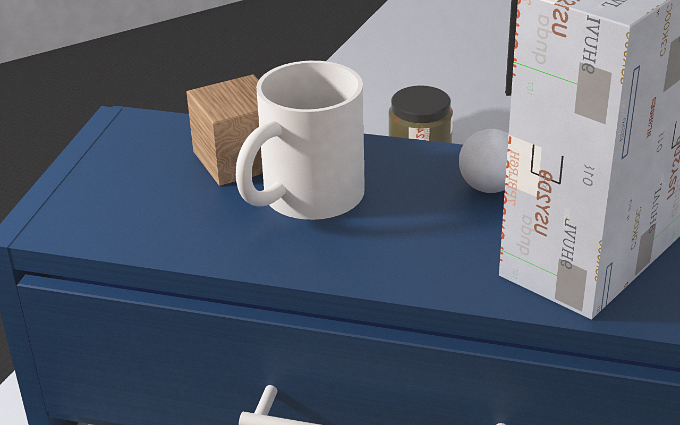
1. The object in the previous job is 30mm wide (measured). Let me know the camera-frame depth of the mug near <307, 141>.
717mm.
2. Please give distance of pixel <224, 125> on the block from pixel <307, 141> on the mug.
73mm.
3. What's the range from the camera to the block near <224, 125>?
762mm.
